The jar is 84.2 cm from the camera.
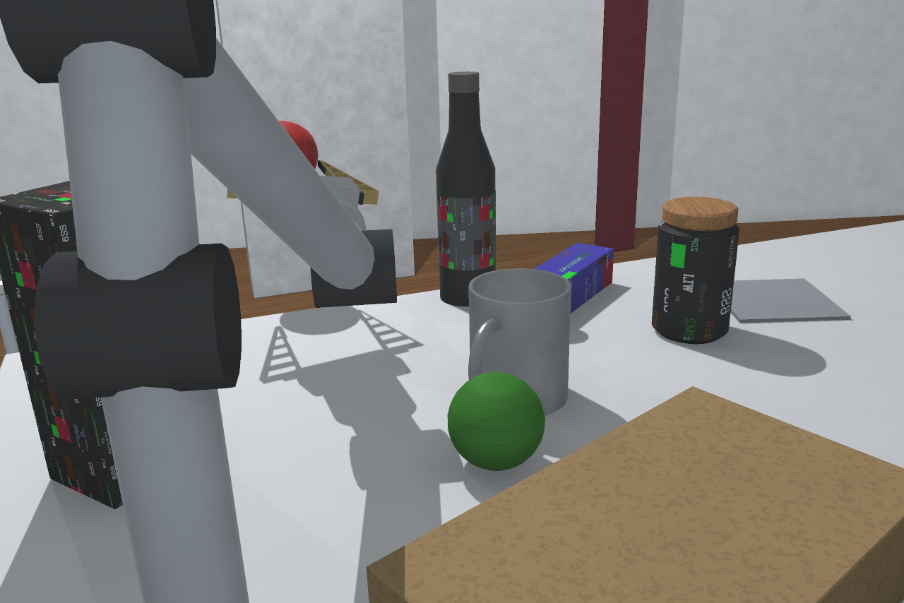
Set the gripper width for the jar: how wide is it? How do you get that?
Distance from the camera ≈ 84.2 cm (given)
Edges: (655, 266), (734, 273)
Span in the image = sqrt((734 - 655)^2 + (273 - 266)^2) = 79 px
Focal length ≈ 810 px
Physical span = distance from the camera * span in the image / focal length = 84.2 * 79 / 810 = 8.2 cm
